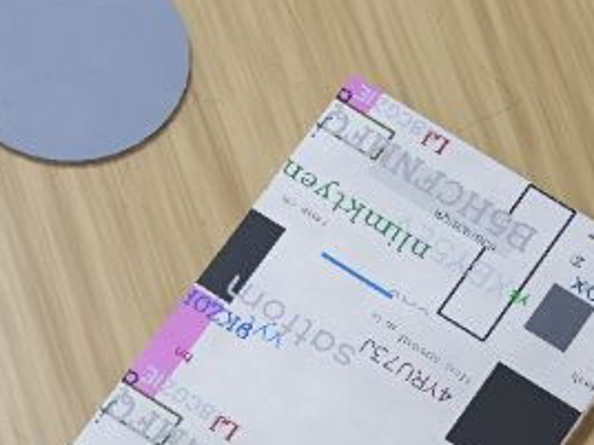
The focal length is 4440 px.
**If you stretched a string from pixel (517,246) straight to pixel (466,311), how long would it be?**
Approx. 0.03 m

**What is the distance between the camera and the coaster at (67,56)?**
Approx. 1.73 m

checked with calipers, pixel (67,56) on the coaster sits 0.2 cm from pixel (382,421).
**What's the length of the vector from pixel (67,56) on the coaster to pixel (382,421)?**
I think there's been a mix-up: it looks like 0.2 m, not 0.2 cm.

